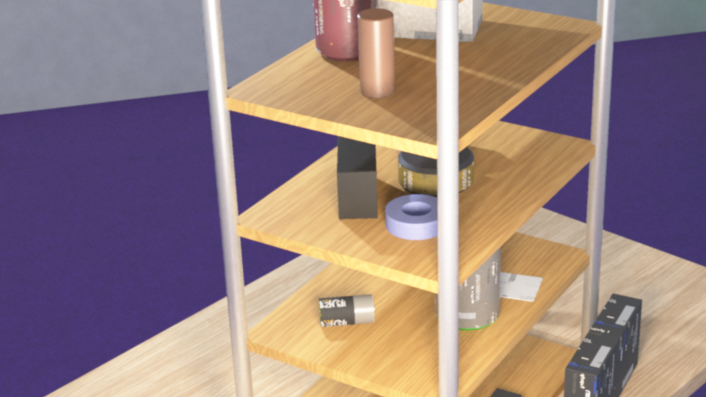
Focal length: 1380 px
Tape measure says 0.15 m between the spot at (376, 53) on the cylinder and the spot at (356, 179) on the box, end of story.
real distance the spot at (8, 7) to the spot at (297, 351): 3.3 m
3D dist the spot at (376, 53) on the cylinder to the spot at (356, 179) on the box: 0.15 m
